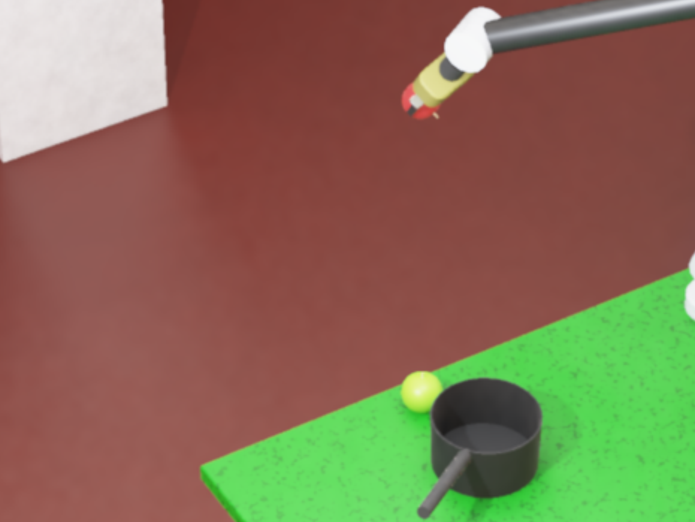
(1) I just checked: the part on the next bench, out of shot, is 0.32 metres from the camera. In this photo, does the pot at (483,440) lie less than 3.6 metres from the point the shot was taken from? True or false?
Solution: false
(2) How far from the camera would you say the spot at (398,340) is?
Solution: 5.9 metres, roughly.
